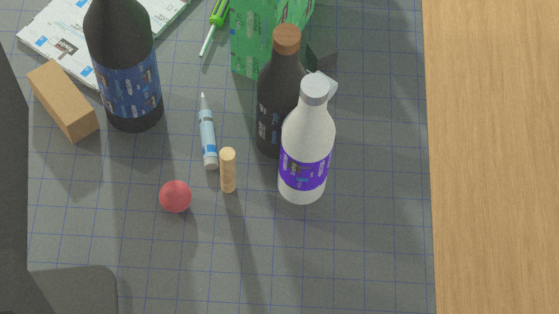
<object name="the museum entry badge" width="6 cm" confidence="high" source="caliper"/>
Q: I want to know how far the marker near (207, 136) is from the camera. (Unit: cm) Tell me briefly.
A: Its depth is about 107.9 centimetres.
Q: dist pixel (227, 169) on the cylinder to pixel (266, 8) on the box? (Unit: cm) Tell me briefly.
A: 19.5 centimetres
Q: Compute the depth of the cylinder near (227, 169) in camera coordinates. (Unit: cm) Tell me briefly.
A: Estimated at 100.4 centimetres.
